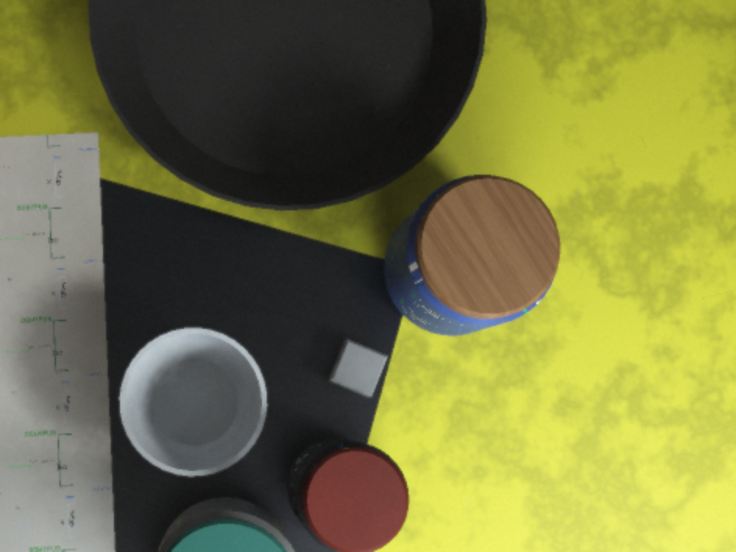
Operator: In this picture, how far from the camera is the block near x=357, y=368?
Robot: 93.2 cm
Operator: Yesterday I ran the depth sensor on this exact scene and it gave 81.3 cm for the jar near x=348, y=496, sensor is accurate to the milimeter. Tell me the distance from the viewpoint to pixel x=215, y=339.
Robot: 88.1 cm
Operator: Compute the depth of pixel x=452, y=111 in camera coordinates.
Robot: 93.4 cm
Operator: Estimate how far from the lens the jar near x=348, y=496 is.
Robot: 81.3 cm
